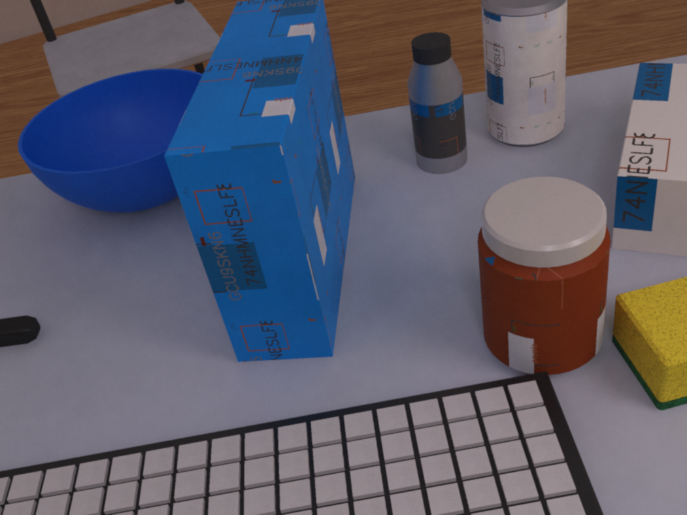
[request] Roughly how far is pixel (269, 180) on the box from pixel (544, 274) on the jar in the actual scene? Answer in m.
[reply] 0.15 meters
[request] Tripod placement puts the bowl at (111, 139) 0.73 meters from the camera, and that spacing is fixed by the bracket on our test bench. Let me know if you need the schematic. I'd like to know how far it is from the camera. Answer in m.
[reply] 0.73 meters
